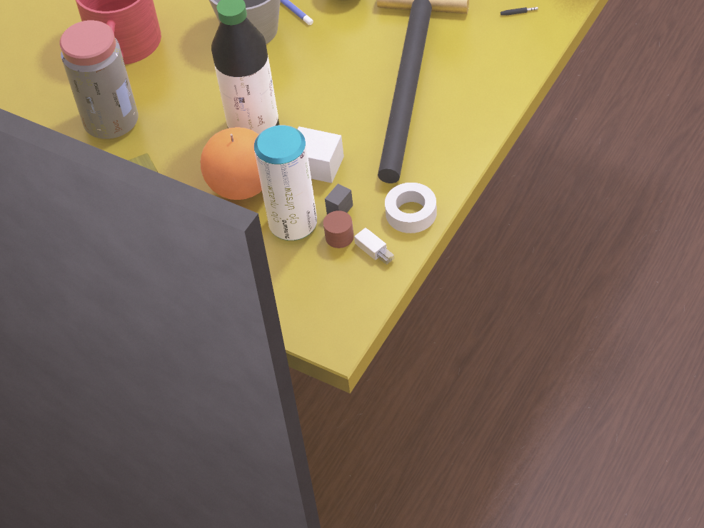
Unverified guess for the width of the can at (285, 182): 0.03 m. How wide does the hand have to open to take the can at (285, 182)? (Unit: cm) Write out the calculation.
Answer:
Distance ≈ 156.3 cm
Opposite edges: (261, 186), (311, 178)
Apparent size = √((311 - 261)² + (186 - 178)²) = 51 px
Focal length ≈ 1510 px
True size = distance × apparent size / focal length = 156.3 × 51 / 1510 = 5.3 cm
